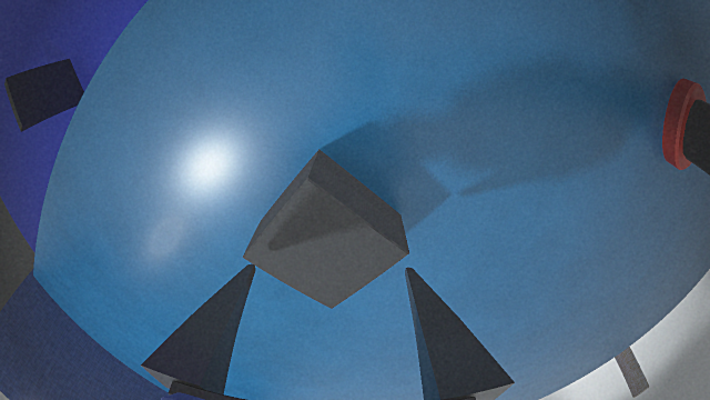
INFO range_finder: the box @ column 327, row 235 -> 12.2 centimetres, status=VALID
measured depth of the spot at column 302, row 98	12.4 centimetres
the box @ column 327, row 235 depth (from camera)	12.2 centimetres
